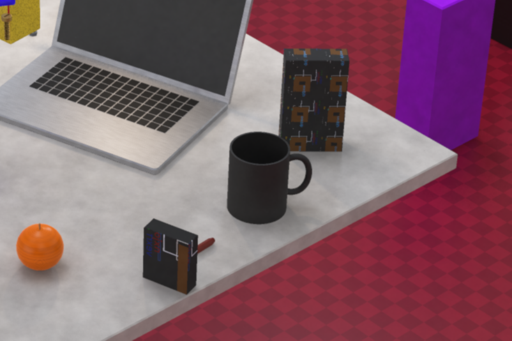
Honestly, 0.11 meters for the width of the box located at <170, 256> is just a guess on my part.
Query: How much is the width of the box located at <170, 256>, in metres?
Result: 0.08
